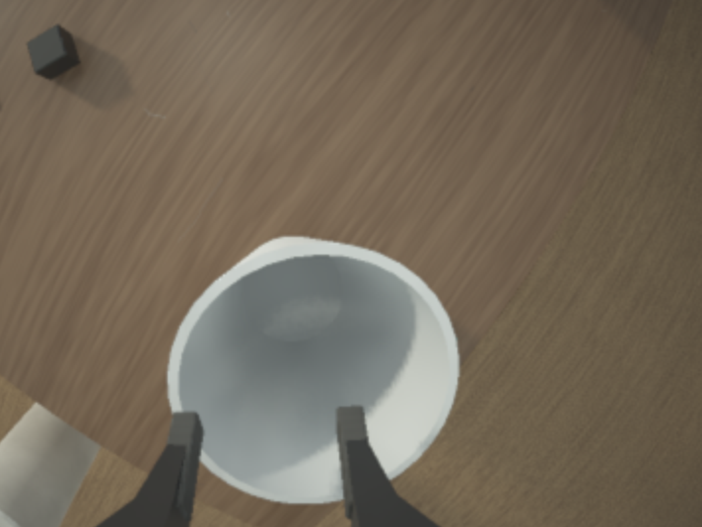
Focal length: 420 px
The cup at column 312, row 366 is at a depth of 19.8 cm.
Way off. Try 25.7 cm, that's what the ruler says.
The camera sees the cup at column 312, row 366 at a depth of 25.7 cm.
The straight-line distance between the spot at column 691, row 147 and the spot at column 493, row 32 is 180.1 cm.
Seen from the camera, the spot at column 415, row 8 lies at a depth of 26.6 cm.
